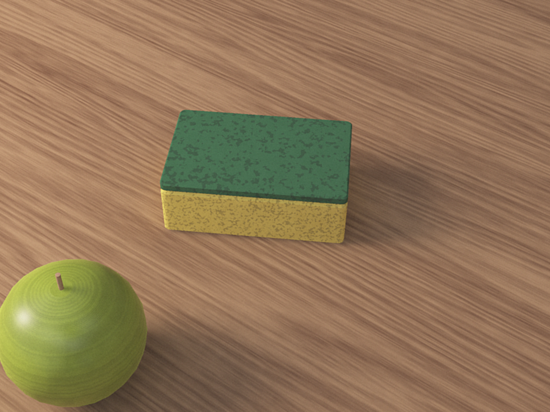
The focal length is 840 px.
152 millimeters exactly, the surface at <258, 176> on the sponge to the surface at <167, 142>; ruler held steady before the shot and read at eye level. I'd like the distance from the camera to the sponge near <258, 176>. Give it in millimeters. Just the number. 705
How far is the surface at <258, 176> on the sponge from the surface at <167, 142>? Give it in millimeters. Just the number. 152
